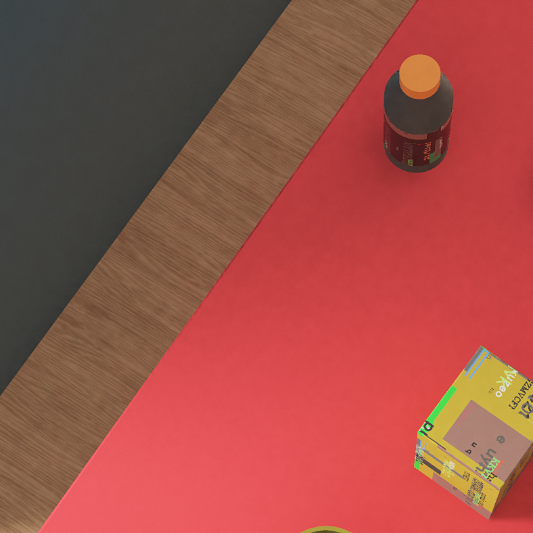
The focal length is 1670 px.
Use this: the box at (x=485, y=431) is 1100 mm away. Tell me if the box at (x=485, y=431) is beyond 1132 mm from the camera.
no
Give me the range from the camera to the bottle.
~1192 mm
